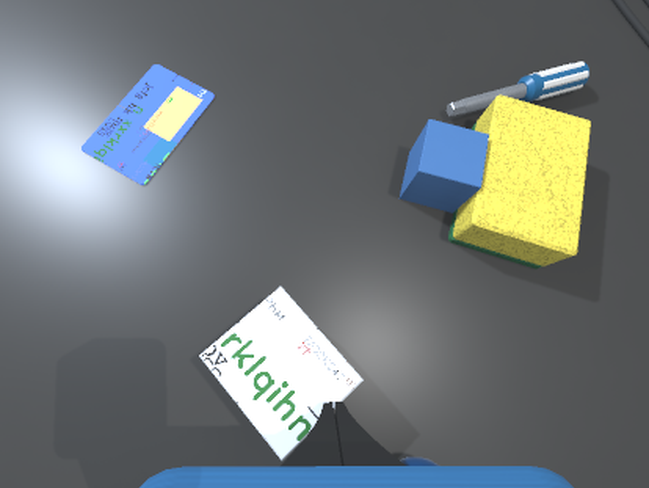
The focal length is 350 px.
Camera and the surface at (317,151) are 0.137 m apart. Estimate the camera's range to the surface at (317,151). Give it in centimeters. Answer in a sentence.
The distance from the camera to the surface at (317,151) is 13.7 centimetres.

